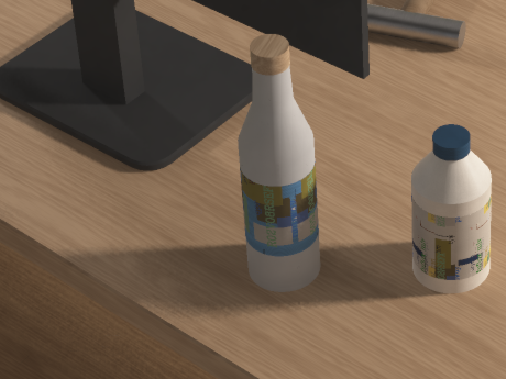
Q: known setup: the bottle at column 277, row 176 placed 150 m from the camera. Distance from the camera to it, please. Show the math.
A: 150 m can't be right, so I'll go by the picture.
True span ≈ 5.8 cm
Edge pixels: (240, 165), (314, 160)
Apparent span = √((314 - 240)² + (165 - 160)²) = 74 px
Focal length ≈ 1940 px
Depth = focal length · true span / apparent span = 1940 · 5.8 / 74 = 152.1 cm
